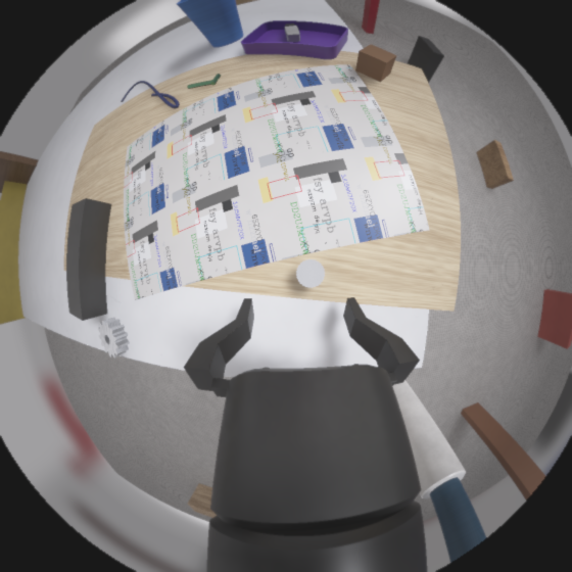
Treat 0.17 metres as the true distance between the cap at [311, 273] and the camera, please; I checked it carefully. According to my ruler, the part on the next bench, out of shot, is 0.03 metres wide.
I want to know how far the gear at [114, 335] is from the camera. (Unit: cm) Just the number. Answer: 21.5
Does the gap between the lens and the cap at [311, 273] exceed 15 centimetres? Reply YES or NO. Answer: YES
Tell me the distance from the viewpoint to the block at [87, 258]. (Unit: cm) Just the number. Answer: 19.1
